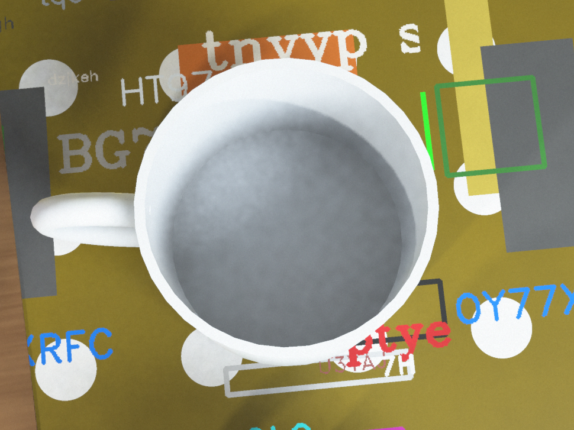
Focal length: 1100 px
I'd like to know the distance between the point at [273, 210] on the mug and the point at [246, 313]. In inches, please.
1.5 inches

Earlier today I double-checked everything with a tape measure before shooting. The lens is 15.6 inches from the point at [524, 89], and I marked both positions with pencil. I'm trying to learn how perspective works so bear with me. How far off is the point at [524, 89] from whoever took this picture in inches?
15.6 inches

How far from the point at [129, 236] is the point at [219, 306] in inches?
1.6 inches

